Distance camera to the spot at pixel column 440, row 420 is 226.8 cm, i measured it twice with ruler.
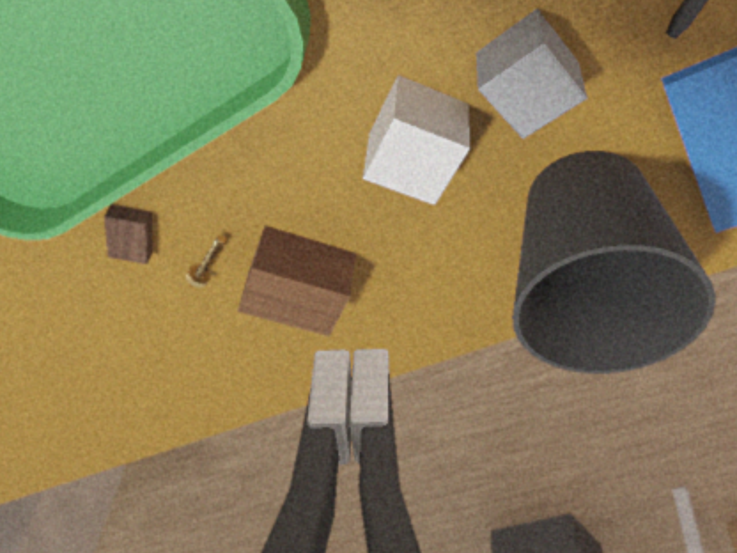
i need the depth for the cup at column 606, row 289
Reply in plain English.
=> The depth is 36.6 cm.
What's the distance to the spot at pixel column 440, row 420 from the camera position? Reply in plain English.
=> 226.8 cm, going by the figure you gave.
